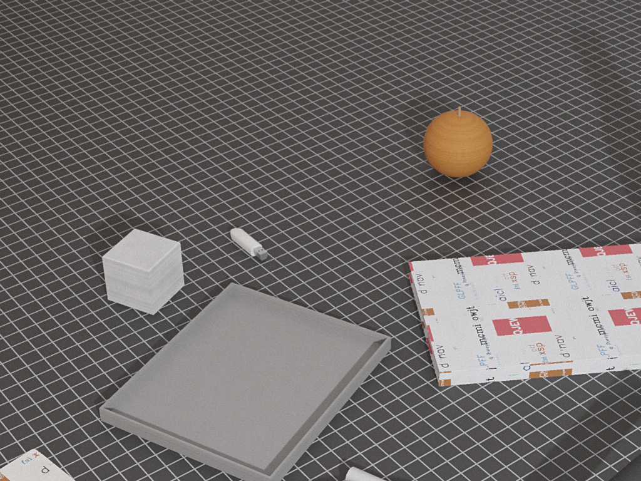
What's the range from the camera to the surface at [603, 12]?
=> It's roughly 1.661 m from the lens.
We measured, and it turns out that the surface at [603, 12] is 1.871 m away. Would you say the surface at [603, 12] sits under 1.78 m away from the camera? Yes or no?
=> no
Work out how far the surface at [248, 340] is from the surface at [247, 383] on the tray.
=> Straight line: 0.063 m.
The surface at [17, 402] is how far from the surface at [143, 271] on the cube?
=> It comes to 0.175 m.
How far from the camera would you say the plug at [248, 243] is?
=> 1.397 m.
